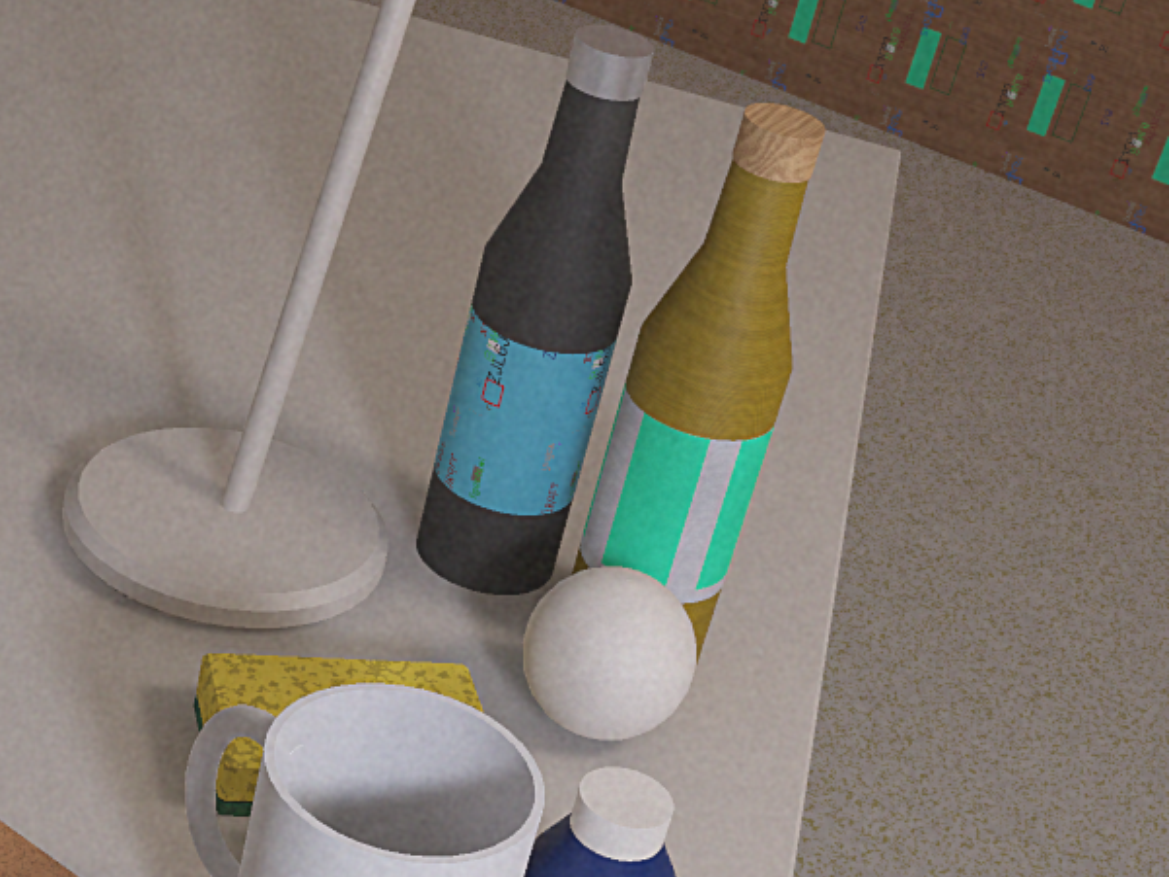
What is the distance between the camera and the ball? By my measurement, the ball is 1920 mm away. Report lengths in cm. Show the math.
Depth = 192.0 cm (from the question)
No estimate is needed, so the answer is 192.0 cm.
